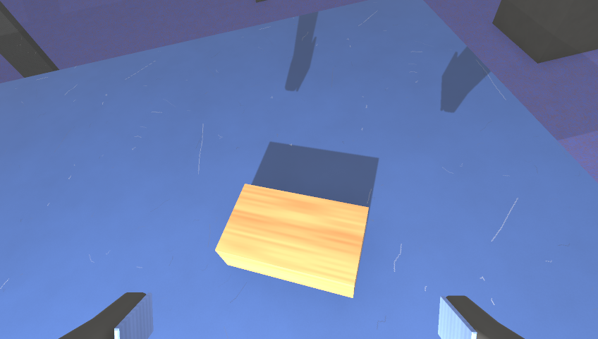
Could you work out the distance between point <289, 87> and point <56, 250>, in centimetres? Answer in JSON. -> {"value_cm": 25.5}
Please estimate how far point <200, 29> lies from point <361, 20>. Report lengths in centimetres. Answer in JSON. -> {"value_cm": 190.5}
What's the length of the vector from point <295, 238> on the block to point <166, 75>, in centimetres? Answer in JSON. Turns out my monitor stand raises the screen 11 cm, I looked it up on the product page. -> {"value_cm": 28}
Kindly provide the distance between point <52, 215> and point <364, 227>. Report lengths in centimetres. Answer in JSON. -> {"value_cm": 26.8}
